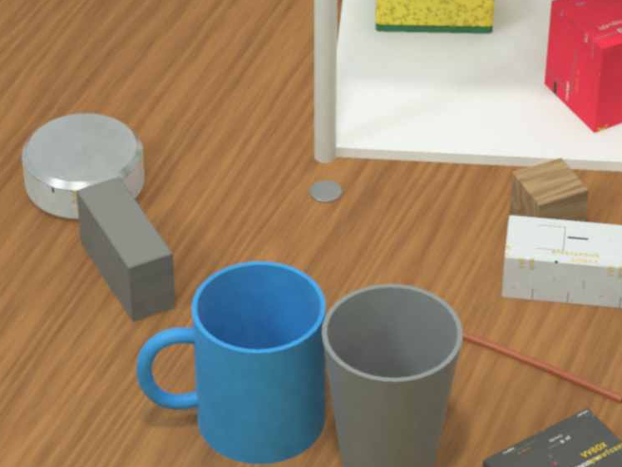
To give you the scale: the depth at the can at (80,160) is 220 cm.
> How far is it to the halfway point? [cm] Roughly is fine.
That would be 110 cm.
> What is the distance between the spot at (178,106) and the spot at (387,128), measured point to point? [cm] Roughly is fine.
Straight line: 22 cm.
